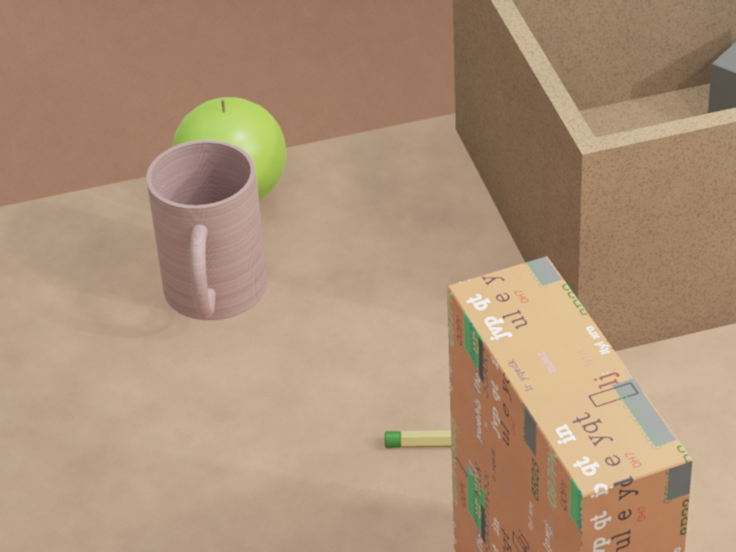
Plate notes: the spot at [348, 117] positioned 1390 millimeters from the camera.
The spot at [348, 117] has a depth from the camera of 1390 millimeters.
